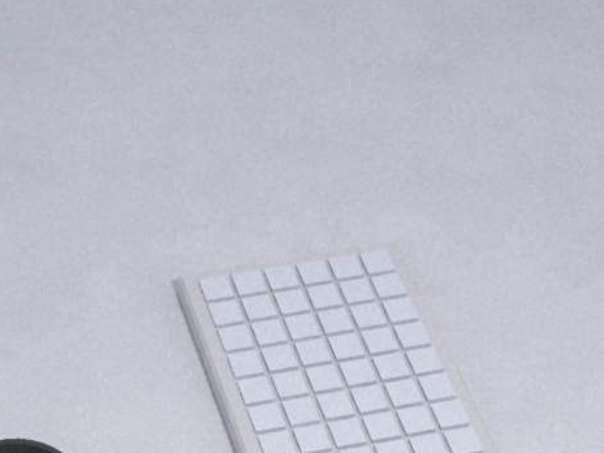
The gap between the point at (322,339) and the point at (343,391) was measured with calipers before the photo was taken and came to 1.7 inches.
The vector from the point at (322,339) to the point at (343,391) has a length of 1.7 inches.
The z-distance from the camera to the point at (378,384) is 47.5 inches.
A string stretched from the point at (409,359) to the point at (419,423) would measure 2 inches.
